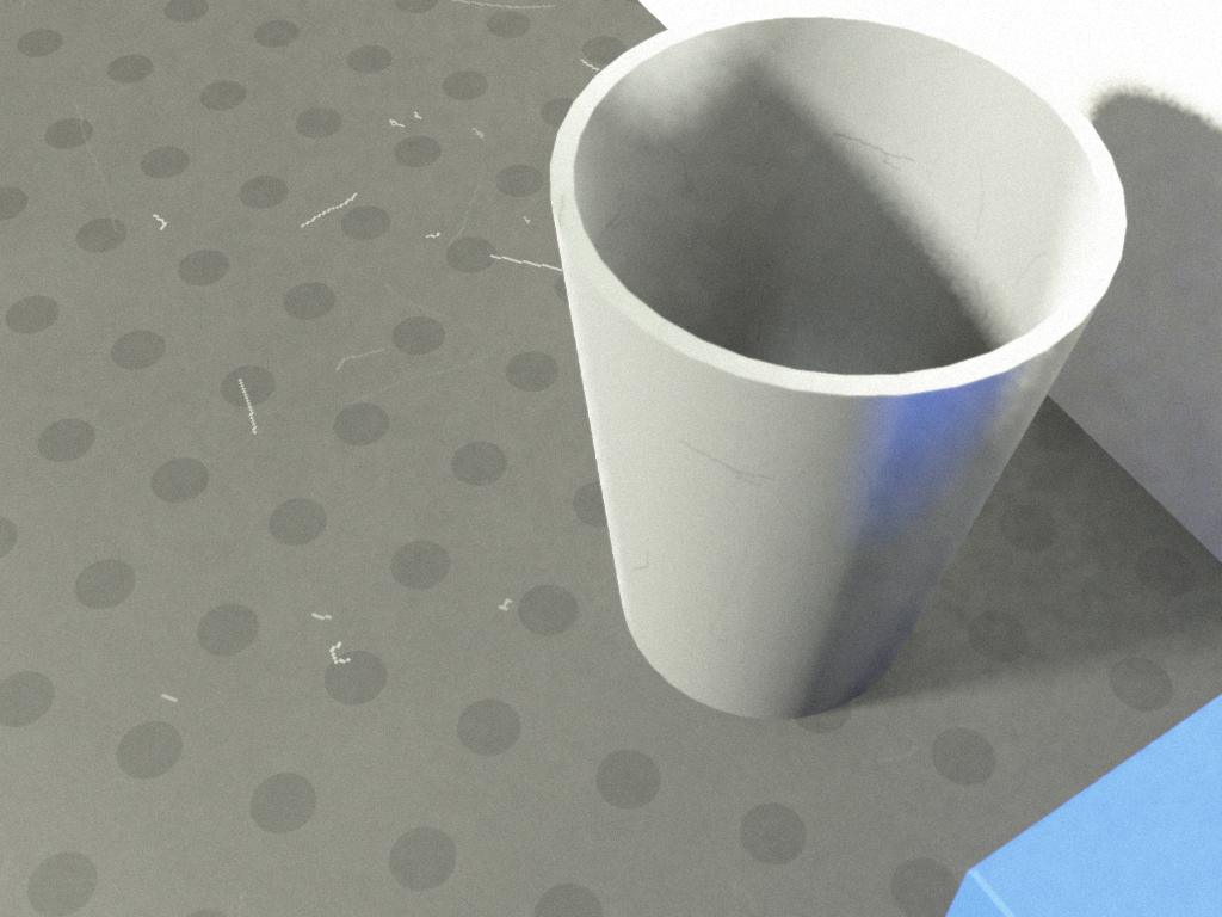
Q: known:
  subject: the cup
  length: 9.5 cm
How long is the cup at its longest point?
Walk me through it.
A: Physical size ≈ 9.5 cm (from the question)
There's nothing to calculate: the length is 9.5 cm.
